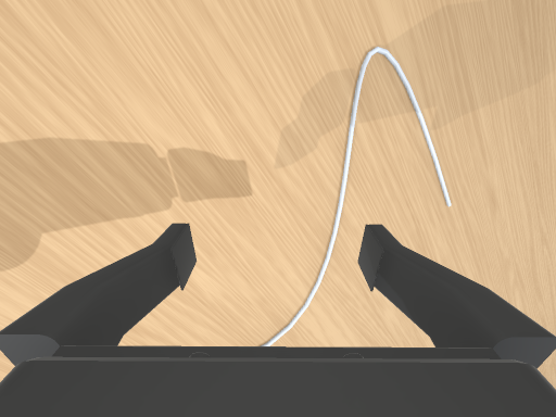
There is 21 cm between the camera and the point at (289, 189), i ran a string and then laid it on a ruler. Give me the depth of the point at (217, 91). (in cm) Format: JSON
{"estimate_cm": 17.2}

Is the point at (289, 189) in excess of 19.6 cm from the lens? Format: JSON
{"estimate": true}

